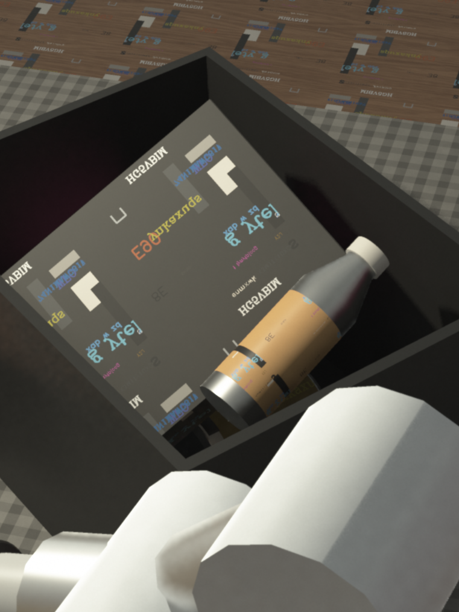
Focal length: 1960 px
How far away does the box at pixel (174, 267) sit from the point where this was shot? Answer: 143.8 cm
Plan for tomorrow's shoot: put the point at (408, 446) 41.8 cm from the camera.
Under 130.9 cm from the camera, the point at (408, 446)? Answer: yes
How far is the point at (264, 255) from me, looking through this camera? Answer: 143.1 cm
